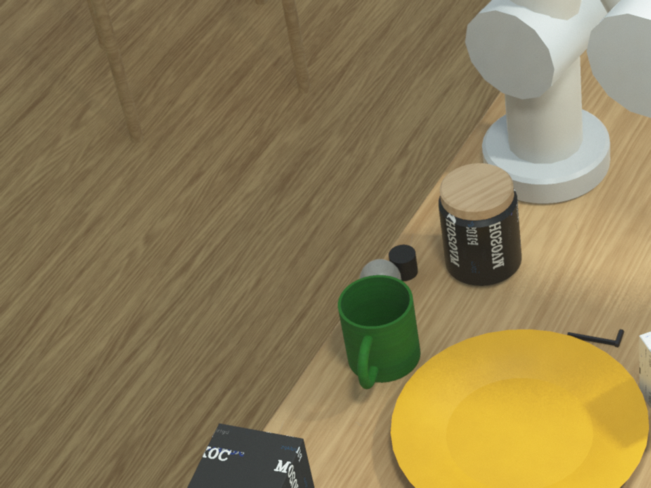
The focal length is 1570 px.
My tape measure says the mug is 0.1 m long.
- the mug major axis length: 0.1 m
